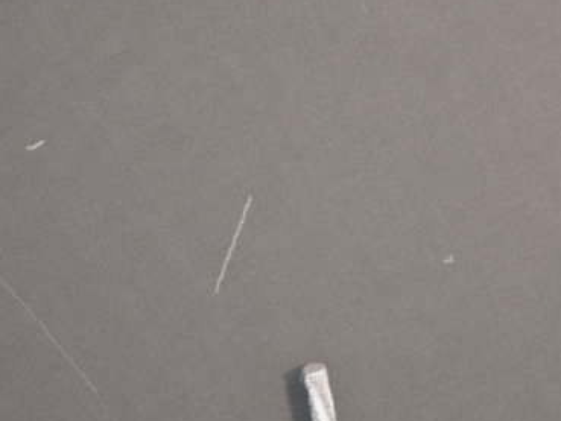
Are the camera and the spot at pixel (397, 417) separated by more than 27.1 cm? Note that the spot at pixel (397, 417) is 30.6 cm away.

Yes

